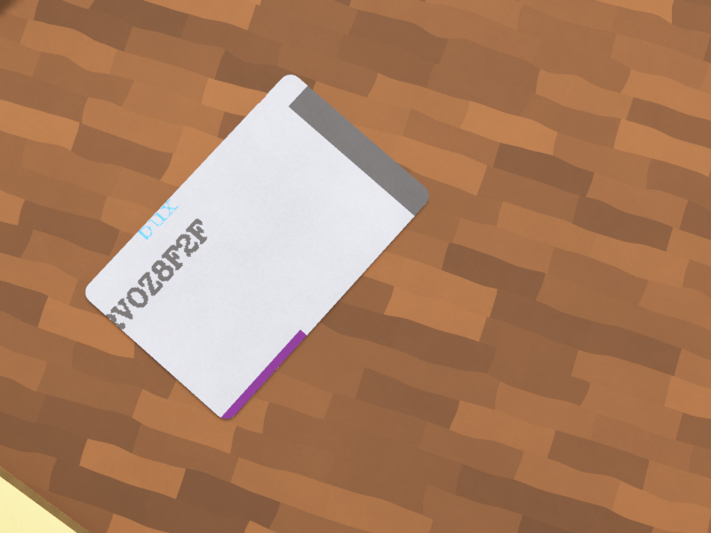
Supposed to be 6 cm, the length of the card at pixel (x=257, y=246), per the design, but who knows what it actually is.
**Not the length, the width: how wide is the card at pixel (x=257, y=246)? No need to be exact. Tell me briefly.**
Looks like 5 cm.

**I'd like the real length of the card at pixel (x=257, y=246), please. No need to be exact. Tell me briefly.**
I'd say 9 cm.

